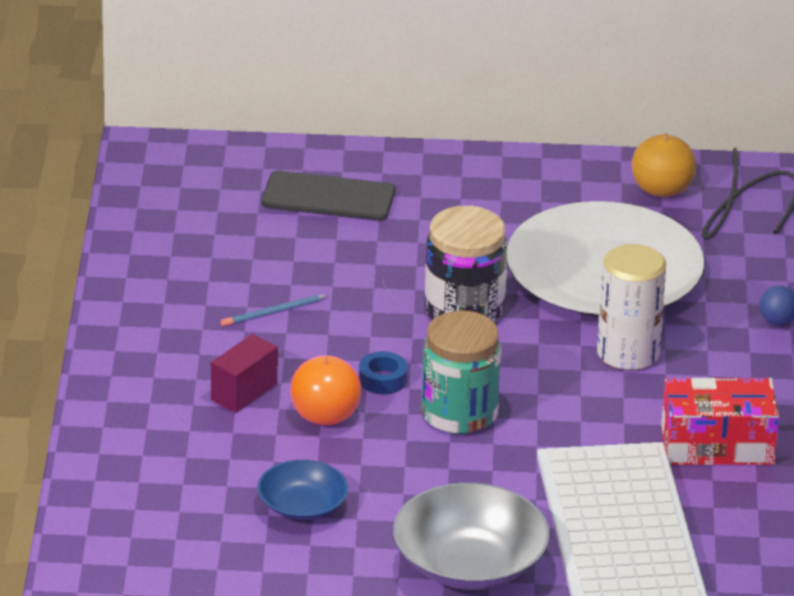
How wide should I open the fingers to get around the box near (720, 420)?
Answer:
0.12m
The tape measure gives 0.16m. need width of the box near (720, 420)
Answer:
0.16m
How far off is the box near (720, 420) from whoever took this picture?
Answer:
5.85m
